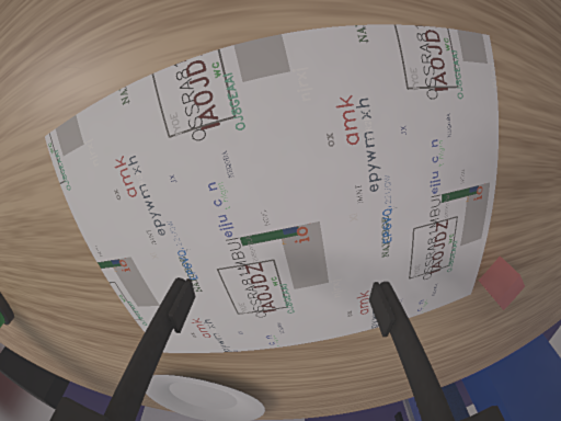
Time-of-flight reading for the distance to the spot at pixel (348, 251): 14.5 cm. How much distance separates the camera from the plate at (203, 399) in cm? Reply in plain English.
It's 23.1 centimetres away.

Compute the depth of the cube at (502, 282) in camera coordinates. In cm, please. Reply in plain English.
It's 14.1 centimetres away.

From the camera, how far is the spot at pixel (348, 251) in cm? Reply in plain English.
It's 14.5 centimetres away.

